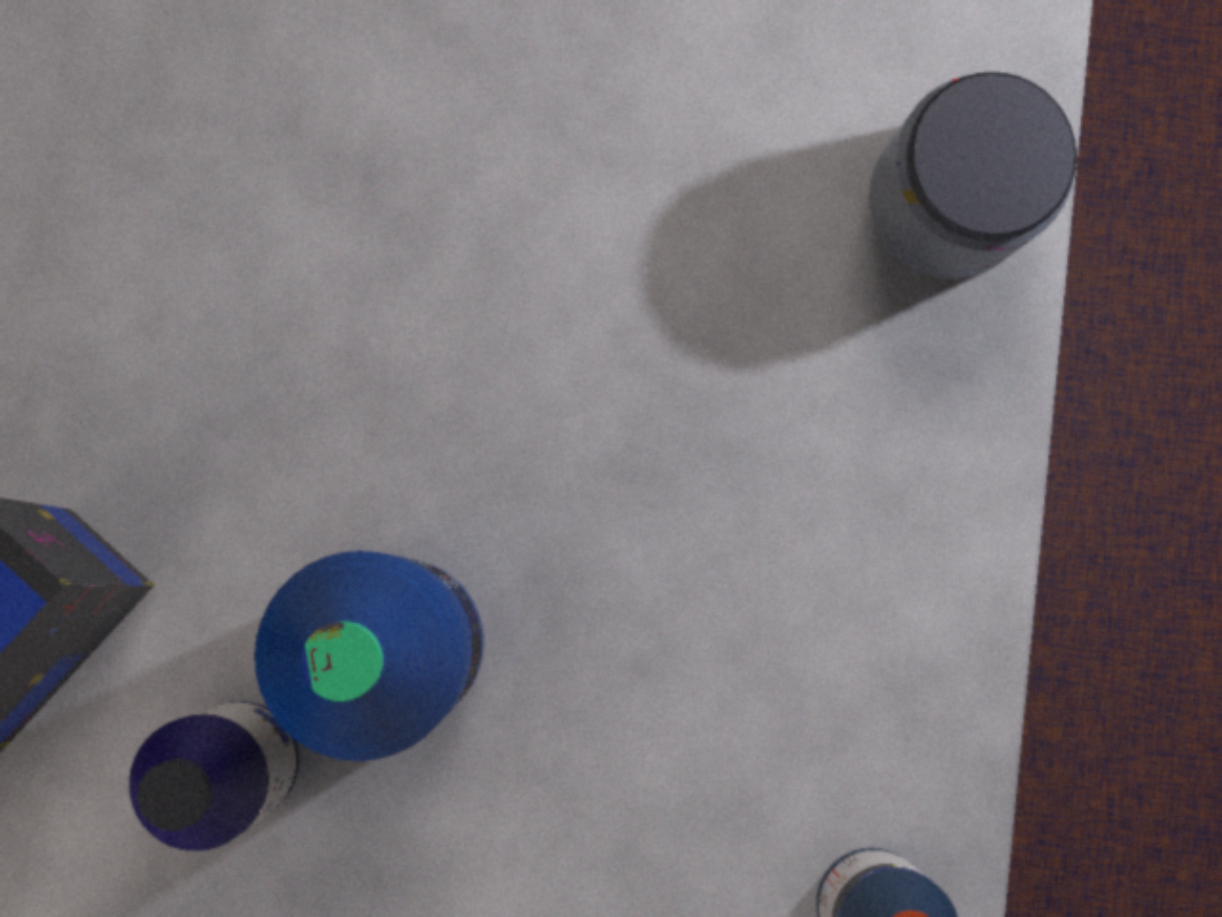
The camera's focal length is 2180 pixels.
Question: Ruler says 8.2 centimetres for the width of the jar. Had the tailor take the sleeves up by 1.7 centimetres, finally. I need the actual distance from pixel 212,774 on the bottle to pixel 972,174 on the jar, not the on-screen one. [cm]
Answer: 45 centimetres.

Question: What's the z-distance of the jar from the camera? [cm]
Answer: 103.6 centimetres.

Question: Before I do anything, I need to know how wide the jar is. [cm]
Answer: 8.2 centimetres.

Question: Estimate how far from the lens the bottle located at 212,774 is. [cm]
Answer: 96.1 centimetres.

